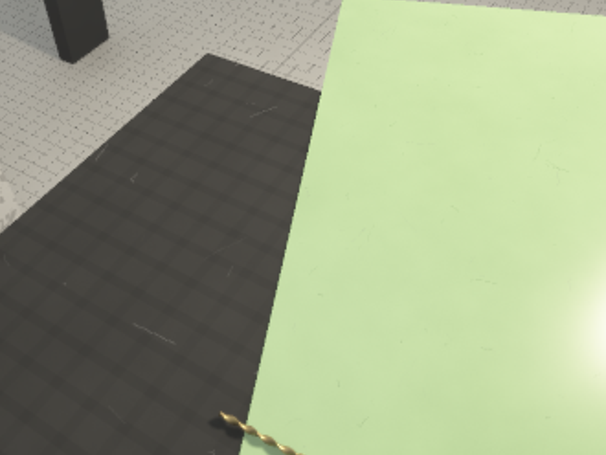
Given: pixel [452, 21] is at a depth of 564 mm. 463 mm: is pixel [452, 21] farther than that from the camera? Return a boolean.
True
